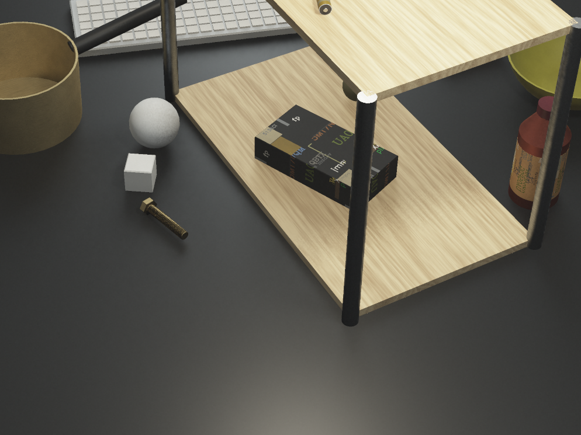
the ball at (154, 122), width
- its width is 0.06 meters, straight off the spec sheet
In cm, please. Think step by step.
Actual span = 6.0 cm (from the question)
Answer: 6.0 cm
